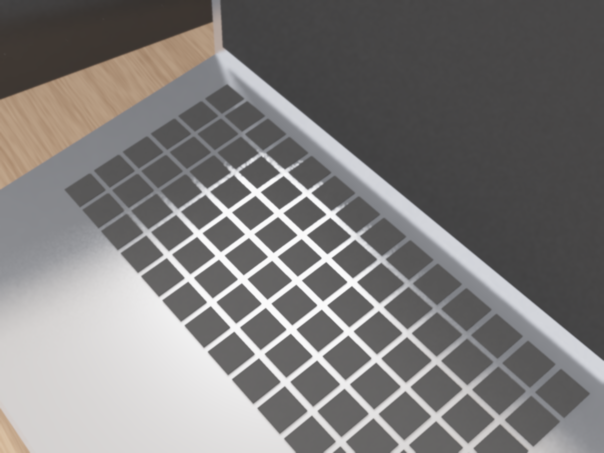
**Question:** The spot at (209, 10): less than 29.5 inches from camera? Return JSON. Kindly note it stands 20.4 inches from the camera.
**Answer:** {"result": true}

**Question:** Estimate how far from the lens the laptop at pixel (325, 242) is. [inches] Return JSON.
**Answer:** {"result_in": 16.1}

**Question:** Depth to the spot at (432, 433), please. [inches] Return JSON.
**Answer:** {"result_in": 13.8}

